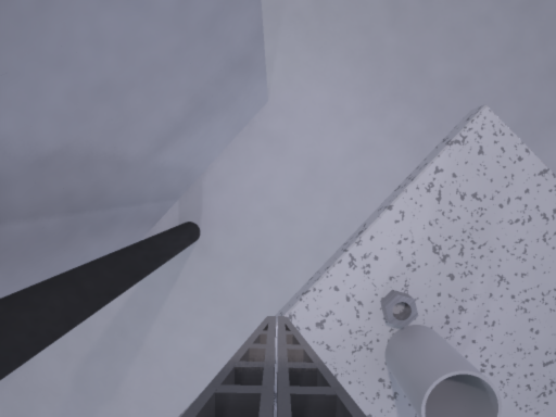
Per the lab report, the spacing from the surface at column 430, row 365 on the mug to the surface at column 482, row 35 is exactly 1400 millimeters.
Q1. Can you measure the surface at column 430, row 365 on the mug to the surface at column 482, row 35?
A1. The segment joining the surface at column 430, row 365 on the mug and the surface at column 482, row 35 has a length of 1400 millimeters.

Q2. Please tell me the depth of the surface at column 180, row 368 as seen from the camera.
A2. The distance from the camera to the surface at column 180, row 368 is 1298 millimeters.

